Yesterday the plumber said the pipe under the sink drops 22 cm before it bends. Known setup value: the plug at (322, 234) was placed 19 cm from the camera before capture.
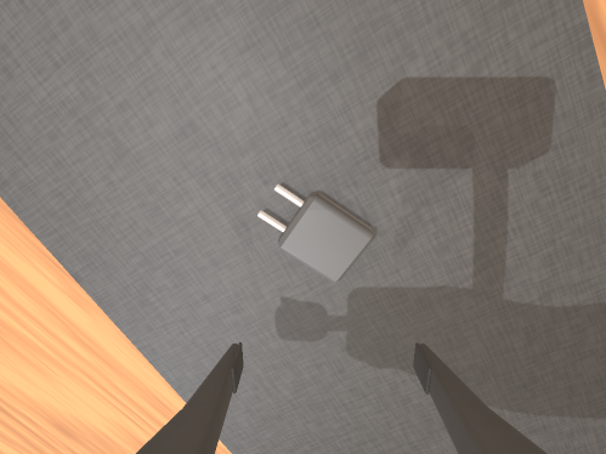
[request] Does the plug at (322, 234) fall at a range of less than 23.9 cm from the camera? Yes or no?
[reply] yes
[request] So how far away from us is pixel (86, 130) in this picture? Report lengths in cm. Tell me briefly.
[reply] 19.2 cm from the camera.
